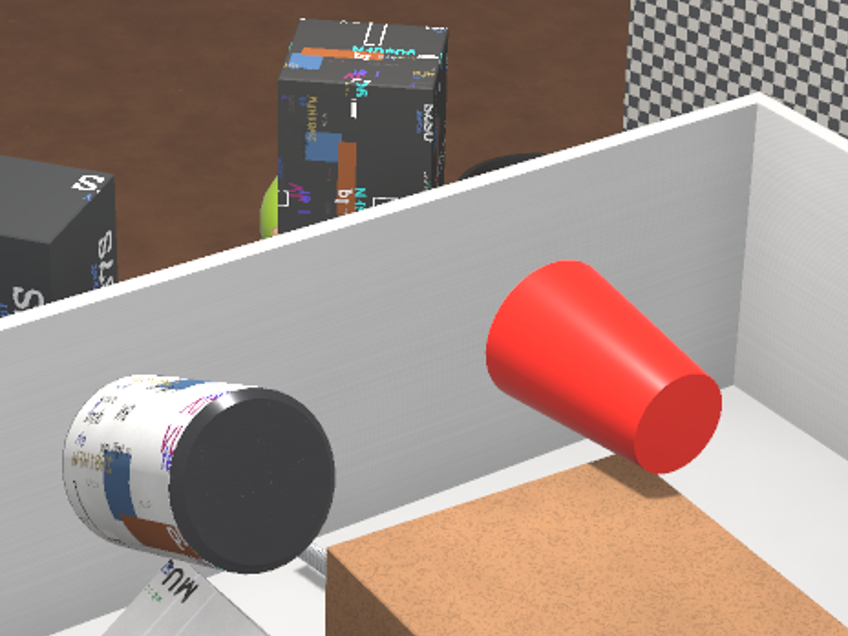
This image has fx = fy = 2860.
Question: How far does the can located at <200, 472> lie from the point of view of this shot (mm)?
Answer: 1112

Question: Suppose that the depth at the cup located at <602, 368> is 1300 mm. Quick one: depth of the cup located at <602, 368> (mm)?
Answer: 1300

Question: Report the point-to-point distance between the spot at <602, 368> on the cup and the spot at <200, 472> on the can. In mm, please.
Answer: 233

